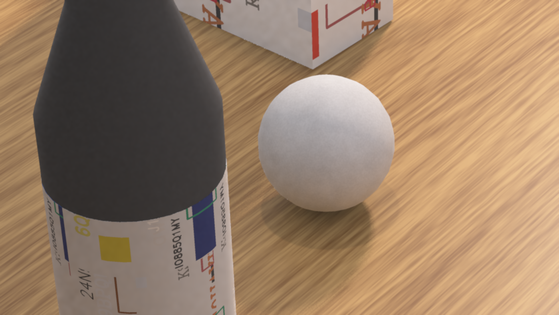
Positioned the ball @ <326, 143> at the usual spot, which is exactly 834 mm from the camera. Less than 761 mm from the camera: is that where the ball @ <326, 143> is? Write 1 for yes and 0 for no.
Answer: 0
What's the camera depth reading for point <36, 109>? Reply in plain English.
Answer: Point <36, 109> has a depth from the camera of 653 mm.
